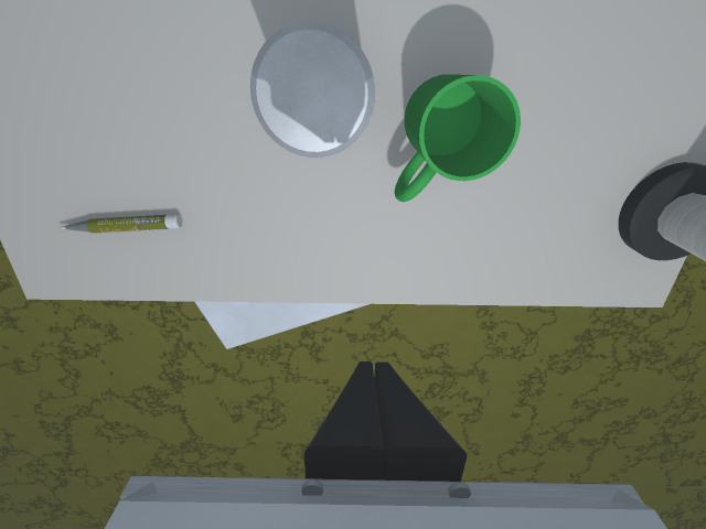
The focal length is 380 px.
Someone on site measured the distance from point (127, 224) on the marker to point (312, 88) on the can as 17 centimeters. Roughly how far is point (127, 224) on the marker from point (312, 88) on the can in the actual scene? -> 17 centimeters.
